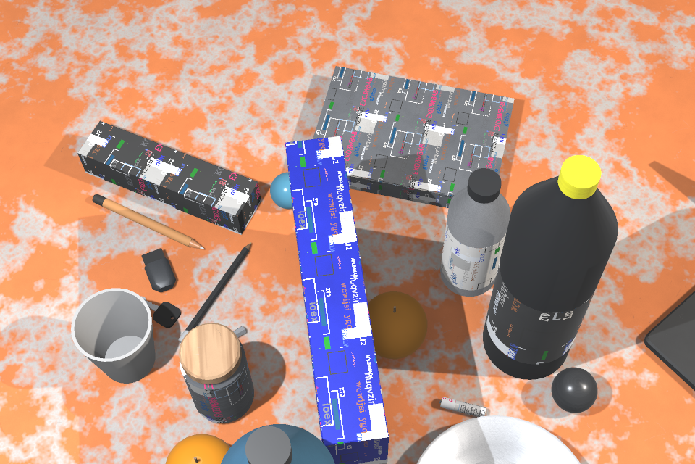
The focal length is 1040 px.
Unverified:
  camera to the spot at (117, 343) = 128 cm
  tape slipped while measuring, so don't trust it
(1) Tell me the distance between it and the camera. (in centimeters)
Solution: 105.3 cm.
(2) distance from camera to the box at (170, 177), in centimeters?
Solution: 110.8 cm.
